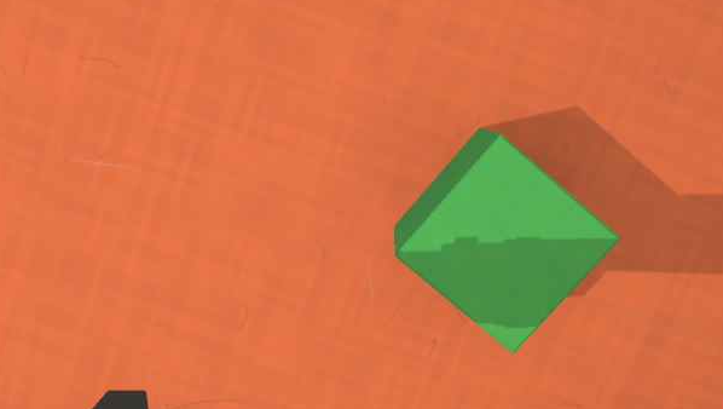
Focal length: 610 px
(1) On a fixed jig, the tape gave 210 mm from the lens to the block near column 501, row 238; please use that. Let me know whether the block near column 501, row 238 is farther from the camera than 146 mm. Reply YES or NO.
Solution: YES
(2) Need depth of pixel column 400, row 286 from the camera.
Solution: 272 mm from the camera.
